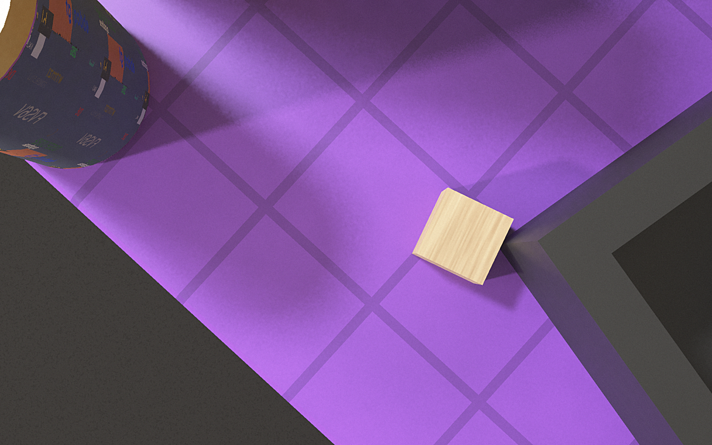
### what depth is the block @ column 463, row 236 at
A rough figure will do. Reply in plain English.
The camera is 13 inches from the block @ column 463, row 236.

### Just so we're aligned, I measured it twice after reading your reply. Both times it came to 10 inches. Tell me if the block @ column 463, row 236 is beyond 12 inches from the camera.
No

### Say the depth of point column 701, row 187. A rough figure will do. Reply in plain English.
That's 8 inches.

